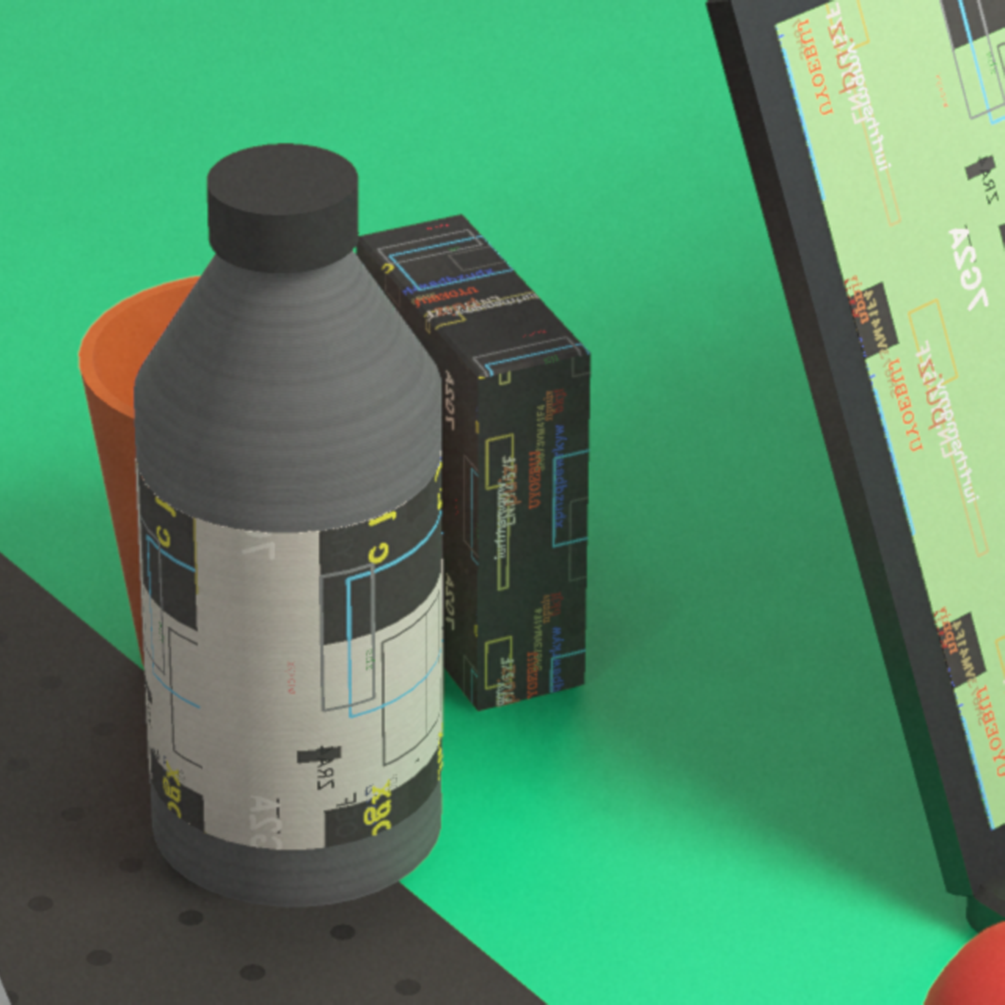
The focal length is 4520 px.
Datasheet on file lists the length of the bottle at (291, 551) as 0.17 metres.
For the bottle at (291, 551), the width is 0.064 metres.
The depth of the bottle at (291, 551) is 0.942 metres.
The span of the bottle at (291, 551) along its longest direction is 0.17 metres.
